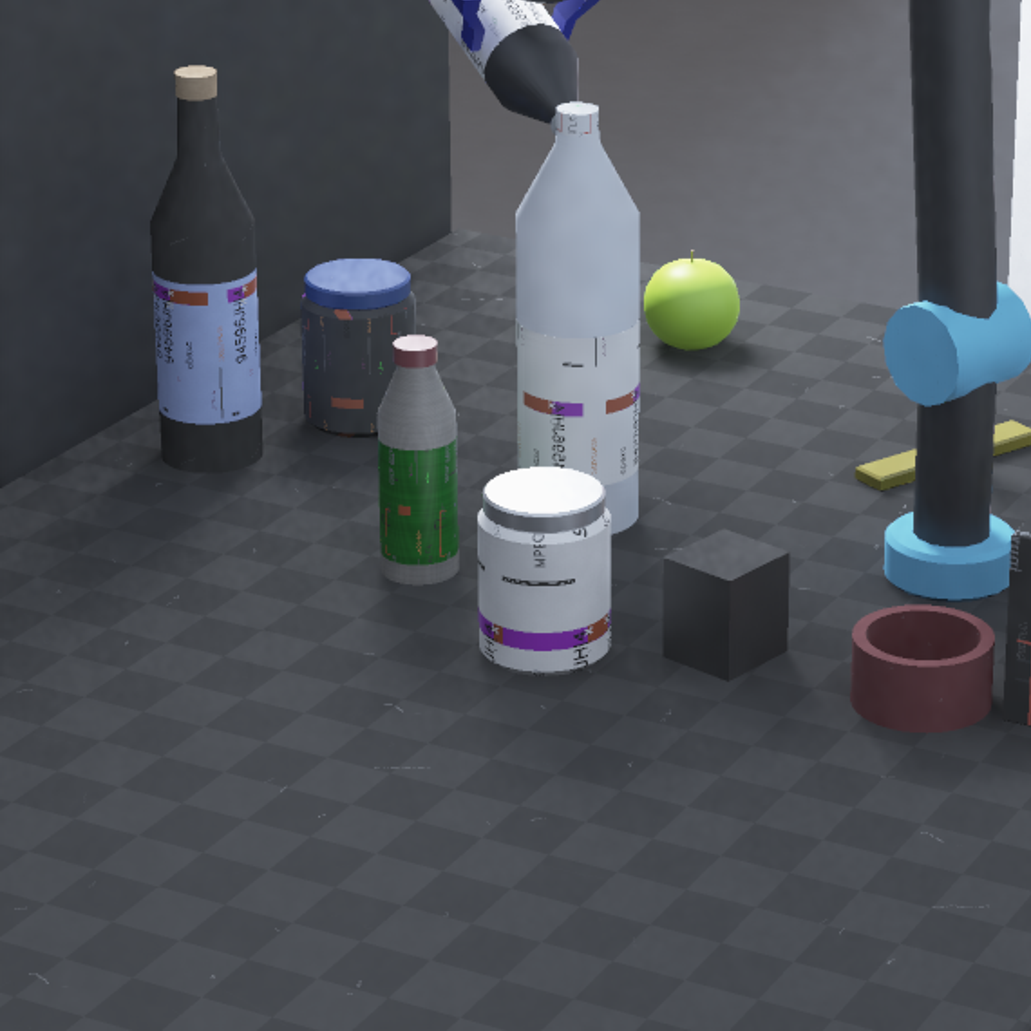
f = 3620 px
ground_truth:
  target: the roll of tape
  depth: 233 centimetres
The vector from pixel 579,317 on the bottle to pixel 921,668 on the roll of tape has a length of 40 centimetres.
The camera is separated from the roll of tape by 233 centimetres.
